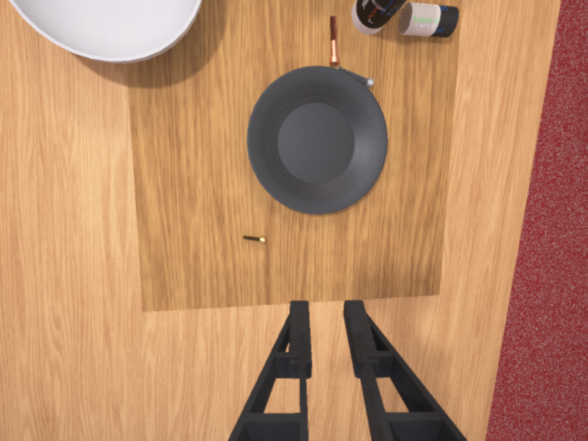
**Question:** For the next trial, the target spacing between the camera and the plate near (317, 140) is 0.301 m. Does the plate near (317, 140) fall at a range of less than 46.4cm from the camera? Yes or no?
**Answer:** yes

